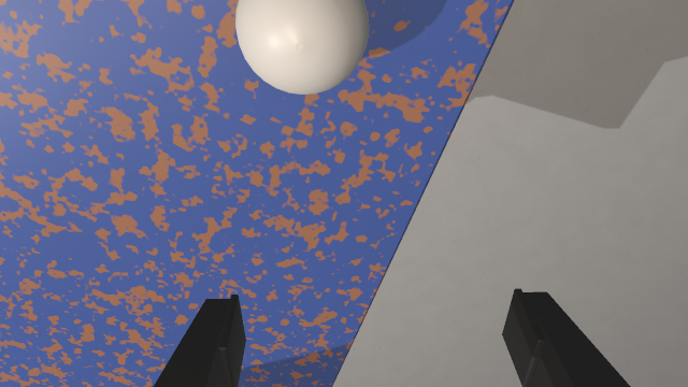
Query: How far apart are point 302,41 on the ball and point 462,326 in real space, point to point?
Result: 145.3 cm
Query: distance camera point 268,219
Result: 29.3 cm
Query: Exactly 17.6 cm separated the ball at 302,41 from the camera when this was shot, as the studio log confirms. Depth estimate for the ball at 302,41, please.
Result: 17.6 cm
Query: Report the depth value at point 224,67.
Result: 23.8 cm
